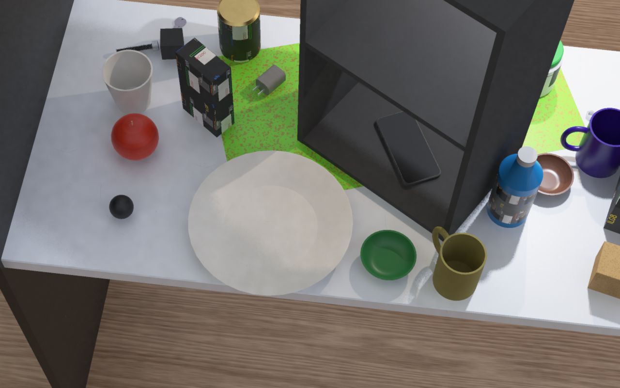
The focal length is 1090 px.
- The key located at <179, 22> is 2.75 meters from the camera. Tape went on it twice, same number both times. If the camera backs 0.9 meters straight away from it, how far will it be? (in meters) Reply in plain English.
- That would be 3.65 meters.
